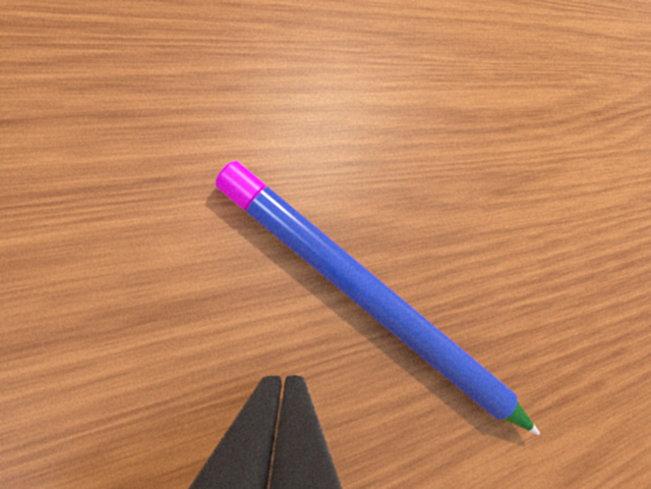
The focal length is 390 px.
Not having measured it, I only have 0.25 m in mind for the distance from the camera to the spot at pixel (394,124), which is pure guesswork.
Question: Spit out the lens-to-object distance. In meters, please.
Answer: 0.154 m from the camera.

